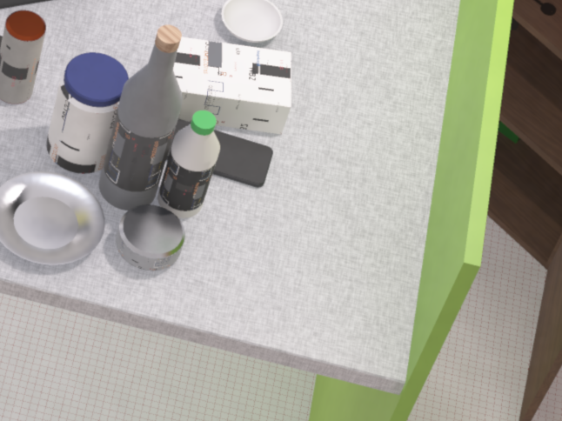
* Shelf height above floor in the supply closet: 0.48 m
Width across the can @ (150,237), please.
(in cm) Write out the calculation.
Depth ≈ 310.2 cm
Edges: (118, 227), (182, 247)
Span in pixels = √((182 - 118)² + (247 - 227)²) = 67 px
Focal length ≈ 2460 px
True span = depth · span in pixels / focal length = 310.2 · 67 / 2460 = 8.4 cm
